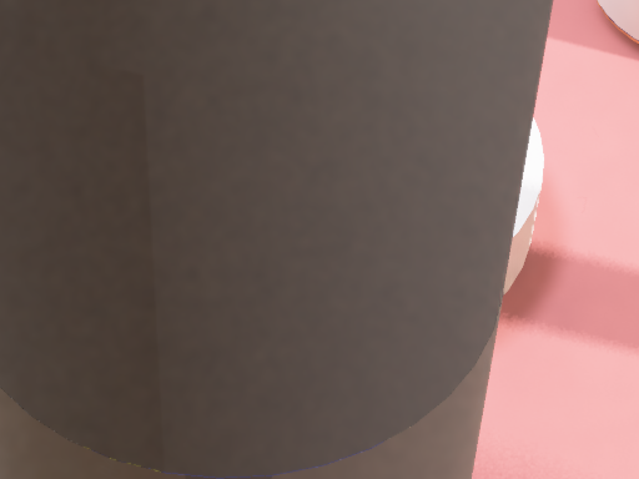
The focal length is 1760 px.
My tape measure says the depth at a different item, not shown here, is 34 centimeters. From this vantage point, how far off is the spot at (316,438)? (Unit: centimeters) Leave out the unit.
25
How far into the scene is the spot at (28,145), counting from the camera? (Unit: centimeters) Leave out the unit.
21.3
